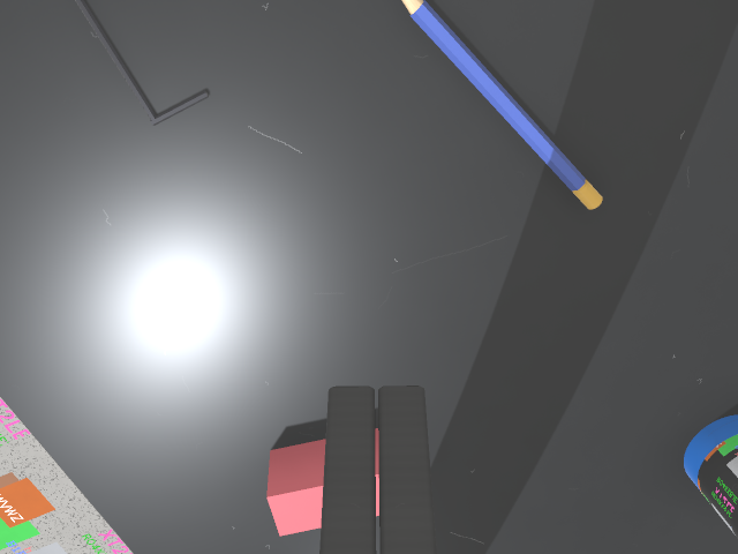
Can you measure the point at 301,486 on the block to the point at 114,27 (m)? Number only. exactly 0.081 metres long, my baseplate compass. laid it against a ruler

0.231

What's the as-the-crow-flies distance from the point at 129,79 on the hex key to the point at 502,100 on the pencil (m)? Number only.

0.159

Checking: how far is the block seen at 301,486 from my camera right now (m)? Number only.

0.318

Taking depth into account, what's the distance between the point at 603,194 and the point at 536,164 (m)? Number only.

0.039

